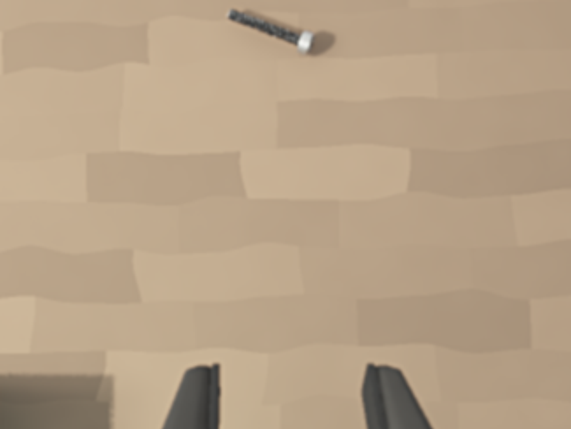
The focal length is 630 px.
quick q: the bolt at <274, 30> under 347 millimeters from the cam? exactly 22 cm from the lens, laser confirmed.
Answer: yes
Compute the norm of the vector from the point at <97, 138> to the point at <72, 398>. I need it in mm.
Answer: ~91 millimeters
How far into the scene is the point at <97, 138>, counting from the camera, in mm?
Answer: ~223 millimeters
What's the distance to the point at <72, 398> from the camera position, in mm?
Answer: ~212 millimeters
